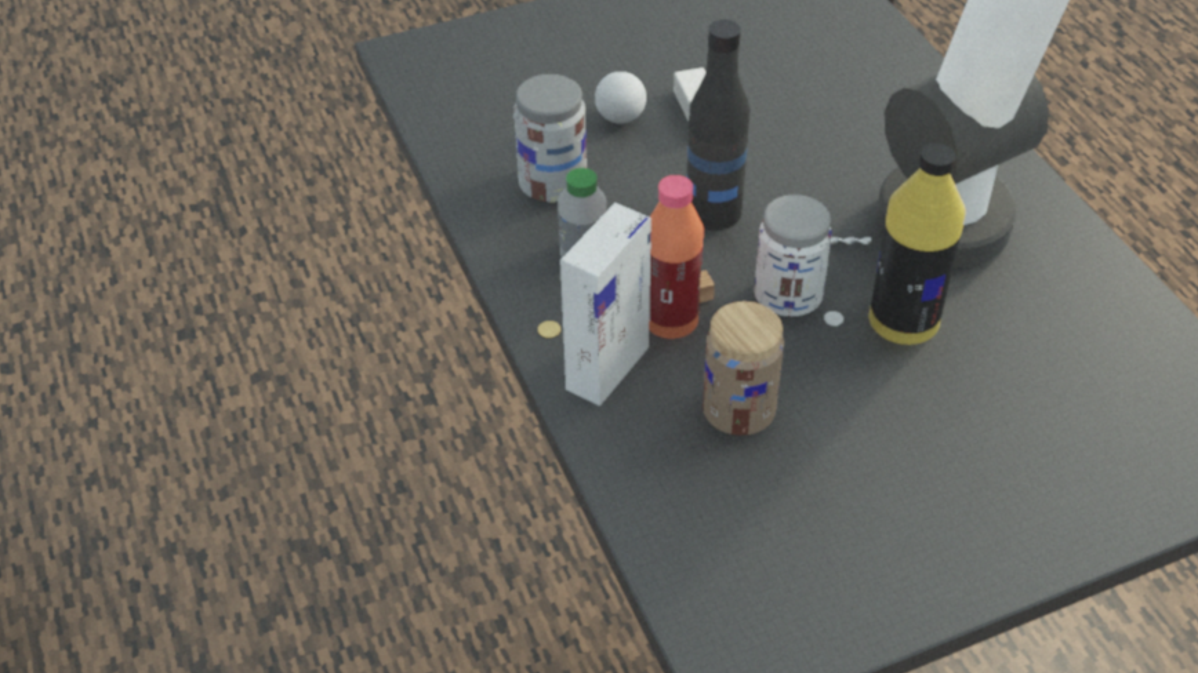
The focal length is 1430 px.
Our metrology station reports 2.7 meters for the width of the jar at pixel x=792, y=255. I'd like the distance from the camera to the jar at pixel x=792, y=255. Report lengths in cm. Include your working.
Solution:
2.7 meters can't be right, so I'll go by the picture.
Physical span ~ 6.6 cm
Endpoints: (757, 251), (827, 258)
Span in pixels = sqrt((827 - 757)**2 + (258 - 251)**2) = 70 px
Depth = focal length * physical span / span in pixels = 1430 * 6.6 / 70 = 134.8 cm
